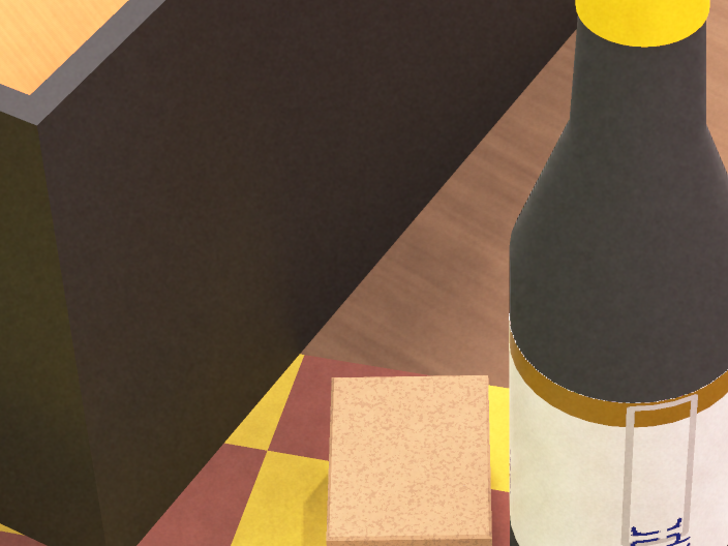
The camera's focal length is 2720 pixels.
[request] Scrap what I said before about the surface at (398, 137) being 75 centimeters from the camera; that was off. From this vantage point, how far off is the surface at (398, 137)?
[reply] Roughly 84 centimeters from the viewpoint.
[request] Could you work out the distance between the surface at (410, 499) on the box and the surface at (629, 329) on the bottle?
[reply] It comes to 12 centimeters.
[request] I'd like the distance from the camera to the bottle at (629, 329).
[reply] About 64 centimeters.
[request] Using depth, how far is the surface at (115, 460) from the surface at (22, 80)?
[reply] Estimated: 13 centimeters.
